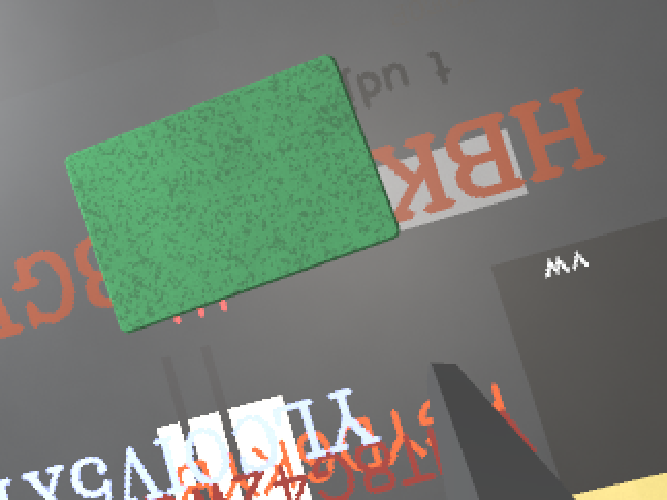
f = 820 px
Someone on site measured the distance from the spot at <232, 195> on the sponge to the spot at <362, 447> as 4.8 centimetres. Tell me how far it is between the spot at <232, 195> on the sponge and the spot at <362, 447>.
4.8 centimetres
